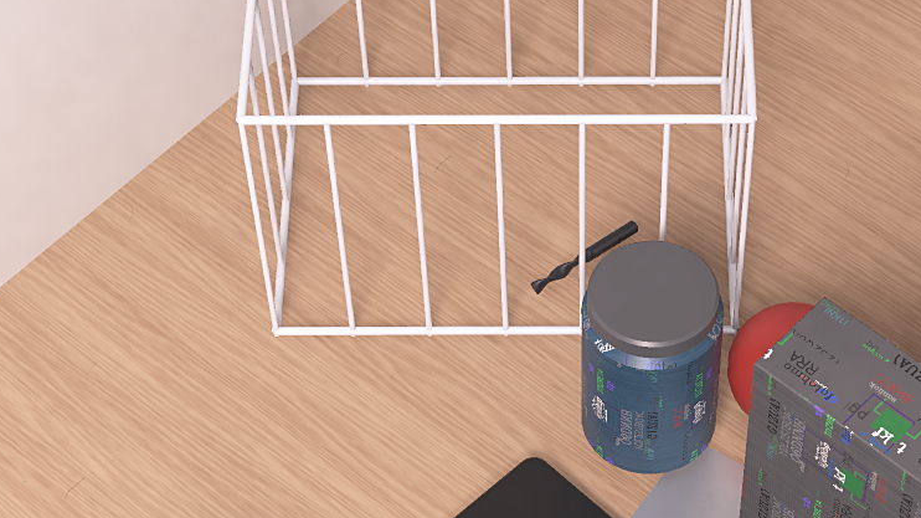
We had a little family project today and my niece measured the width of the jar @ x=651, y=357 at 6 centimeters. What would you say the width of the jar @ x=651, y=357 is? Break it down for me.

True span = 6.0 cm (your figure)
So the width is 6.0 cm.
